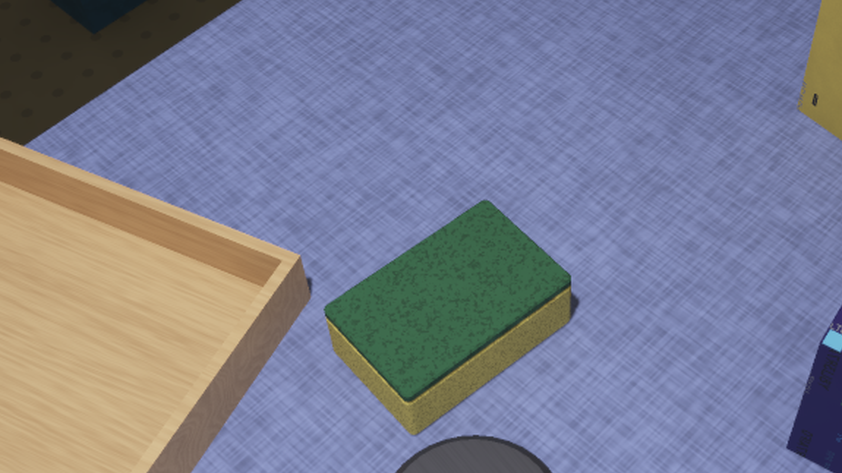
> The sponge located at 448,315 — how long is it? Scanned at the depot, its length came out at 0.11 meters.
0.11 meters
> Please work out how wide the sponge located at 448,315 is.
0.076 meters
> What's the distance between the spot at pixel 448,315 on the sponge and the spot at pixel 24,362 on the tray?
0.222 meters
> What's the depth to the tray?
0.662 meters
